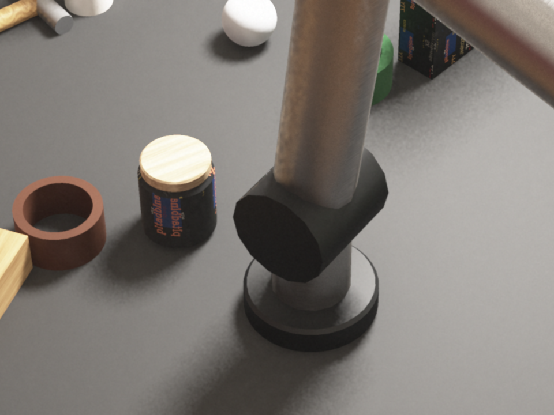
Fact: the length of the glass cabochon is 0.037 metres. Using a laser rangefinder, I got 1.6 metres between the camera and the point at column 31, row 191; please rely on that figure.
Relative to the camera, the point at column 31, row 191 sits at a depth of 1.6 metres.
